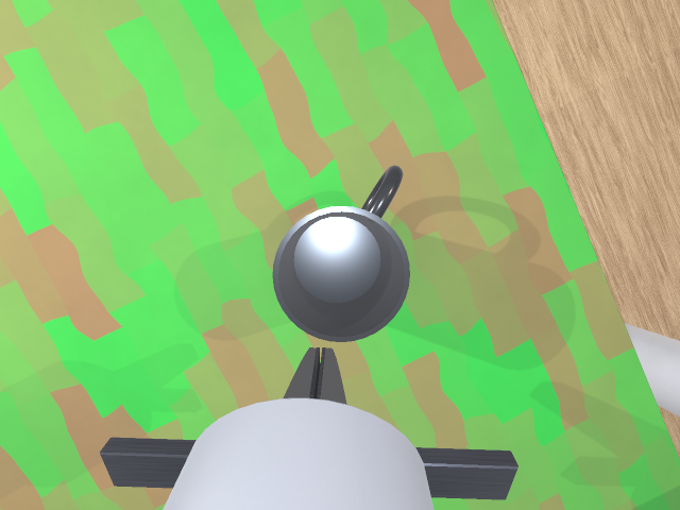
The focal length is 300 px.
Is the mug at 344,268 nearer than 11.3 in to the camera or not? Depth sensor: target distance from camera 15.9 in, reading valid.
No.
